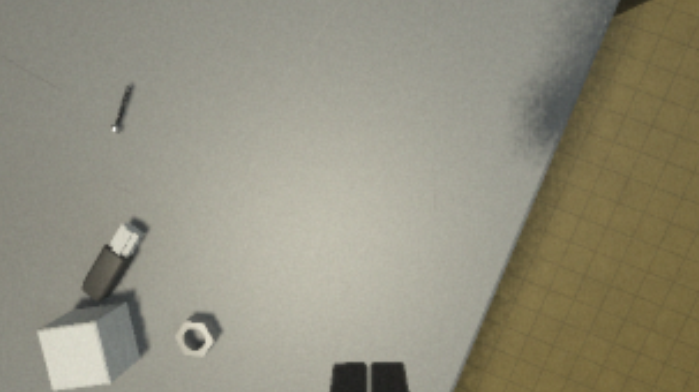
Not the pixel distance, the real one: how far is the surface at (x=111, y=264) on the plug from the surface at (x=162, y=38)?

about 12.6 cm

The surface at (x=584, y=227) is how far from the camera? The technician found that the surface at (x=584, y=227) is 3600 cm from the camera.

3600 cm can't be right. It looks like about 112.2 cm.

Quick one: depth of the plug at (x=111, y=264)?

about 37.6 cm

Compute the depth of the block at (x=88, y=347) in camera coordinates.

about 36.3 cm

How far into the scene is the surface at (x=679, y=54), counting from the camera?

about 105.3 cm

